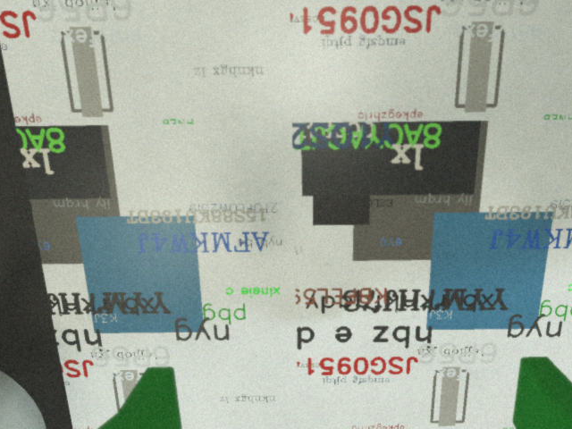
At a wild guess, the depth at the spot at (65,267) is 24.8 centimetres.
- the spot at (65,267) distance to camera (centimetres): 18.9
